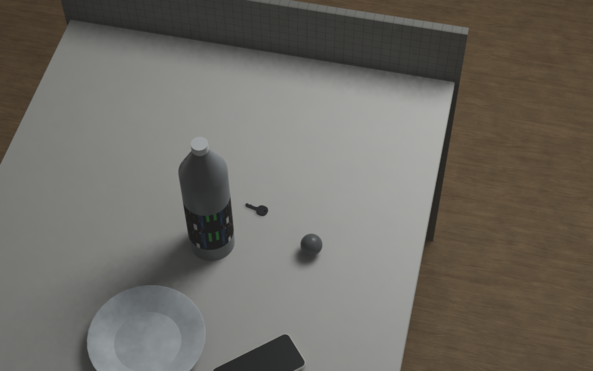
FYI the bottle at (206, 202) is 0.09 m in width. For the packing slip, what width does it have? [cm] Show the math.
Physical size = 9.0 cm (given)
So the width is 9.0 cm.
